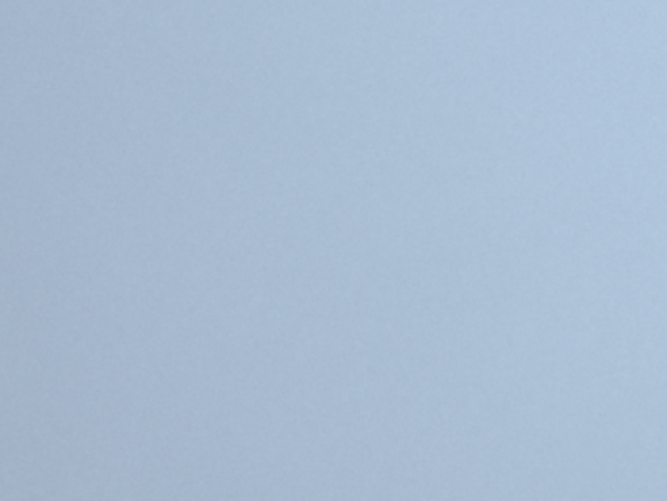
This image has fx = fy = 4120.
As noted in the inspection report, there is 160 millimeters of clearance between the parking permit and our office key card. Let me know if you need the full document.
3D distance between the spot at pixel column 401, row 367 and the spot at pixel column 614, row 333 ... 17 millimeters
